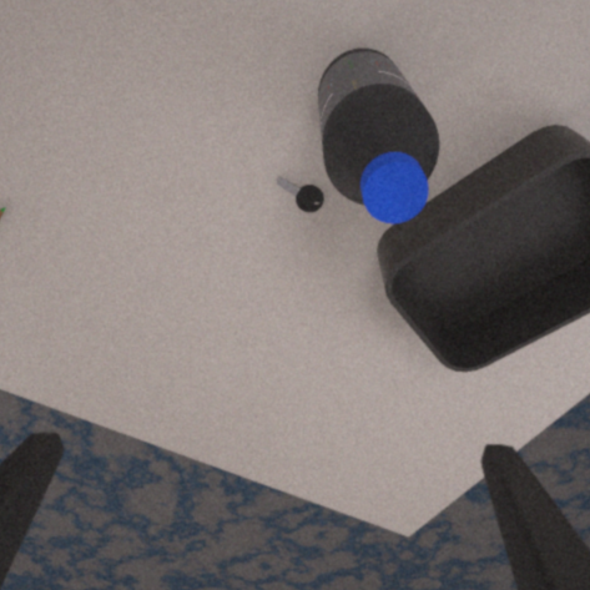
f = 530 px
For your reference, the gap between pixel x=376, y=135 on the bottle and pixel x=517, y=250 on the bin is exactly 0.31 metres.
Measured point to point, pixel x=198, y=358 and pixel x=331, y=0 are 0.41 metres apart.
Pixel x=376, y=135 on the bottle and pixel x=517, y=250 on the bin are 0.31 metres apart.
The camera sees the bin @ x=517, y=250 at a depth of 0.55 metres.
